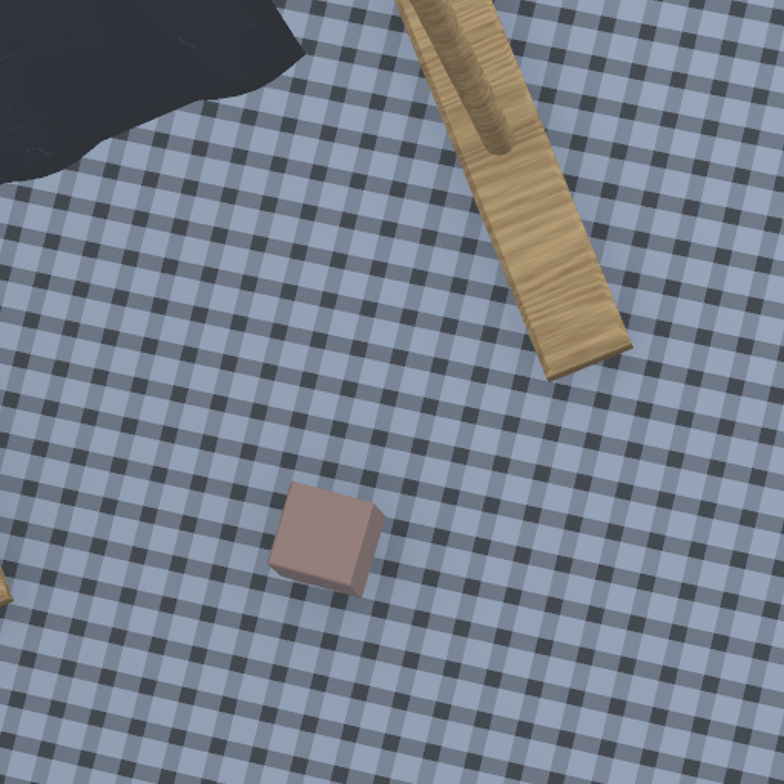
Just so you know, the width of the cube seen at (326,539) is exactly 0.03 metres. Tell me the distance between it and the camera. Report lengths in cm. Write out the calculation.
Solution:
Real span = 3.0 cm (your figure)
Endpoints: (278, 525), (373, 552)
Span in pixels = sqrt((373 - 278)^2 + (552 - 525)^2) = 99 px
Focal length: about 4790 px
Distance from the camera = focal length * real span / span in pixels = 4790 * 3.0 / 99 = 145.2 cm
